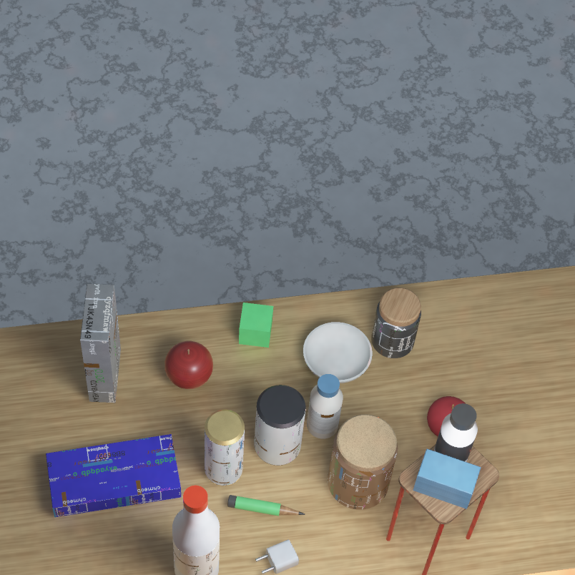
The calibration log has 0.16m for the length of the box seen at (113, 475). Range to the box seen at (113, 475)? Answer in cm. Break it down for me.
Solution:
True span ≈ 16.0 cm, as given
Edge pixels: (49, 485), (176, 465)
Span in the image = sqrt((176 - 49)^2 + (485 - 465)^2) = 129 px
Focal length ≈ 1410 px
Distance = focal length * true span / span in the image = 1410 * 16.0 / 129 = 174.9 cm
